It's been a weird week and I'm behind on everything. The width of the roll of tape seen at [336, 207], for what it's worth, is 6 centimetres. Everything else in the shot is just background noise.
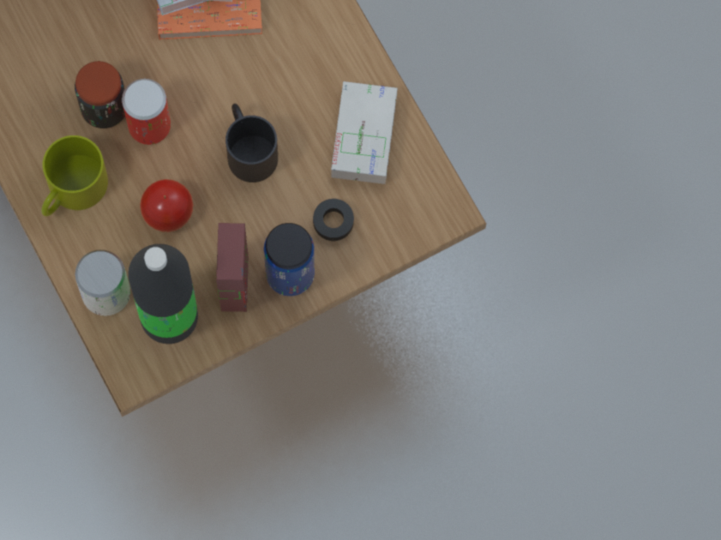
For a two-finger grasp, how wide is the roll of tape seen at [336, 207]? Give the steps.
Physical size = 6.0 cm (as stated)
No estimate is needed, so the answer is 6.0 cm.
